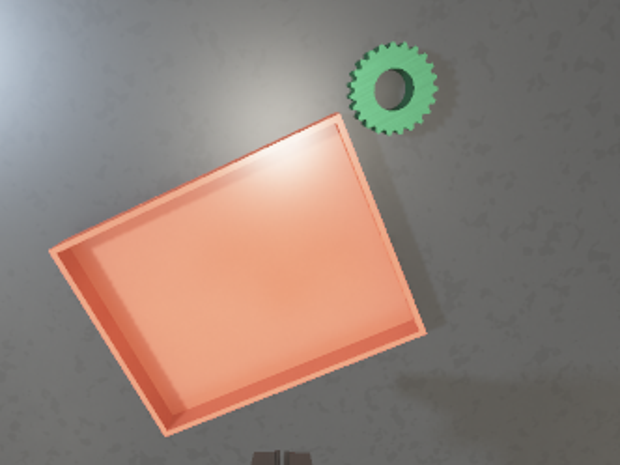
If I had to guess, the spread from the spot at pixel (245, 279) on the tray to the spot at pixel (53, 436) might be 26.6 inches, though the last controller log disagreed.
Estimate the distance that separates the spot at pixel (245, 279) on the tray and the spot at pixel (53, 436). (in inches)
about 4.5 inches
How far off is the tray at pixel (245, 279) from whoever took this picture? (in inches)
about 8.3 inches
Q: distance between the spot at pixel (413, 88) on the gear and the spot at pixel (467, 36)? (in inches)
about 1.1 inches
